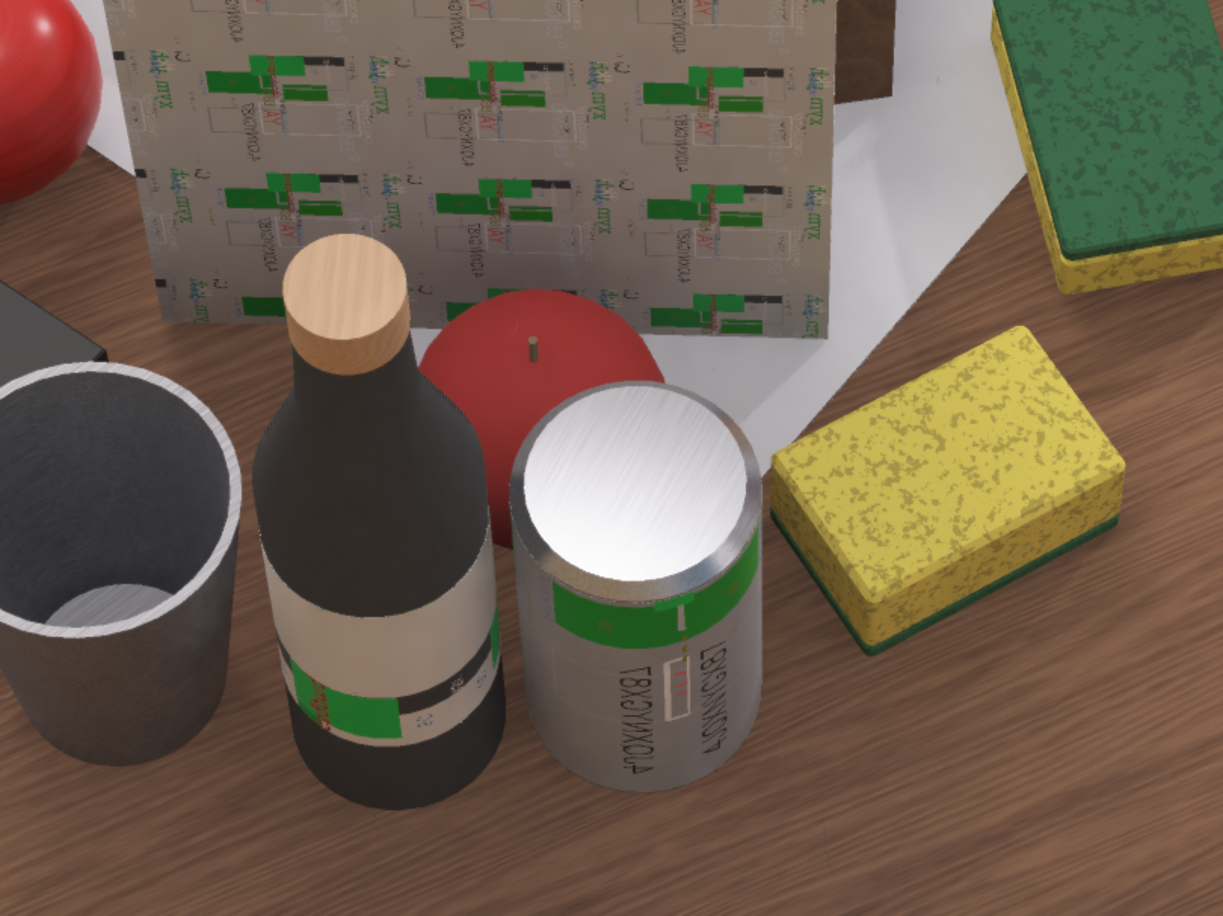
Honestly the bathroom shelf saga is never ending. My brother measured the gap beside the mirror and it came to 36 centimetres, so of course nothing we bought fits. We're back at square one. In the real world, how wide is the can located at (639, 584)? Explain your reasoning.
Distance from the camera ≈ 141.0 cm
Edges: (517, 587), (761, 587)
Size in pixels = 761 − 517 = 244 px
Focal length ≈ 5350 px
Actual size = distance from the camera × size in pixels ÷ focal length = 141.0 × 244 ÷ 5350 = 6.4 cm
